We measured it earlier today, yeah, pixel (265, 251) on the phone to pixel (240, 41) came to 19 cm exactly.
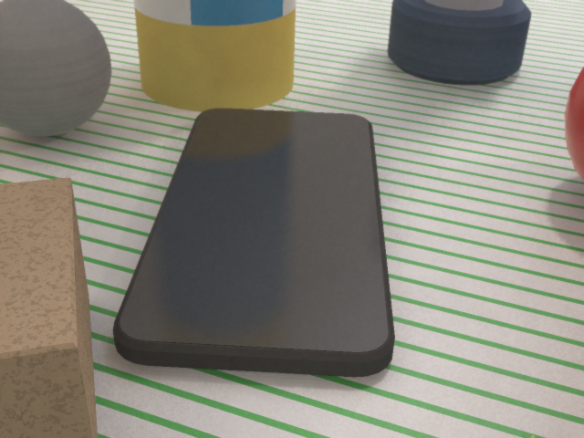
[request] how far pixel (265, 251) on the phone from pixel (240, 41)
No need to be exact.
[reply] 19 cm
